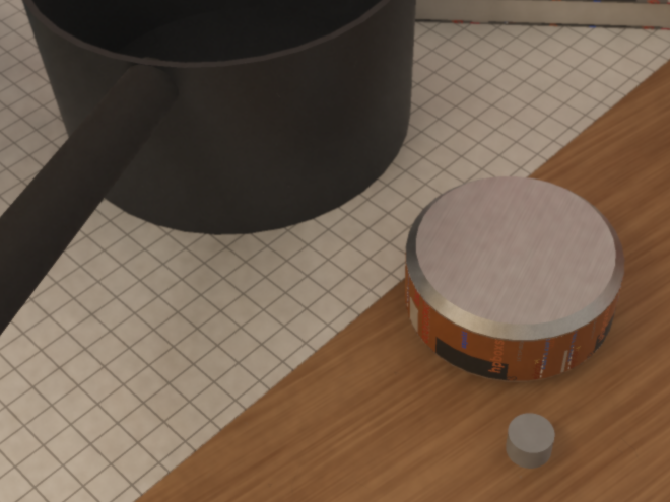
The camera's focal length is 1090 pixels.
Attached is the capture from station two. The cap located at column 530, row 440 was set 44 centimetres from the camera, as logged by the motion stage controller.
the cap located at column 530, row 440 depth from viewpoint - 44 centimetres
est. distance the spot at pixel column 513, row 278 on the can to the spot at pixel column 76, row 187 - 19 centimetres
